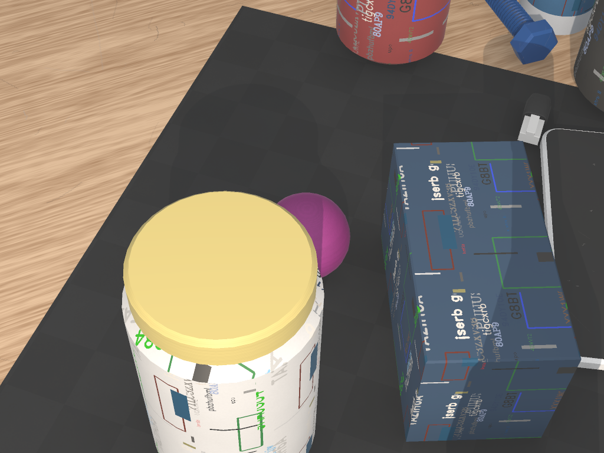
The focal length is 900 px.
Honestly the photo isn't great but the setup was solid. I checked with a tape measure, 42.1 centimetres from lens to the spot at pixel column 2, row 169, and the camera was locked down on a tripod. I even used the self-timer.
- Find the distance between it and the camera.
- 42.1 centimetres
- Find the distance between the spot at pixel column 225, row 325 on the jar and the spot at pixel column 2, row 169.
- 22 centimetres
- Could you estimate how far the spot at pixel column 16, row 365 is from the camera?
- 35.6 centimetres
